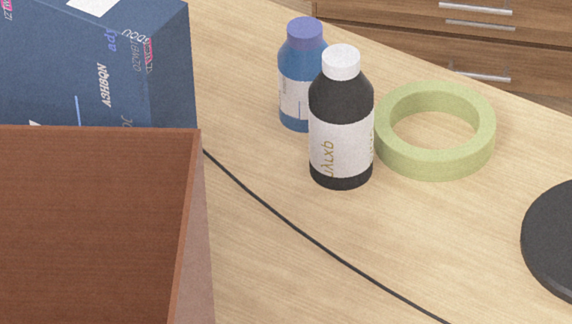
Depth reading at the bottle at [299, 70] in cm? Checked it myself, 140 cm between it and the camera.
140 cm.
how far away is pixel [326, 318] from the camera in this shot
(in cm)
128.8 cm.
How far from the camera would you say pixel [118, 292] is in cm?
122.5 cm.
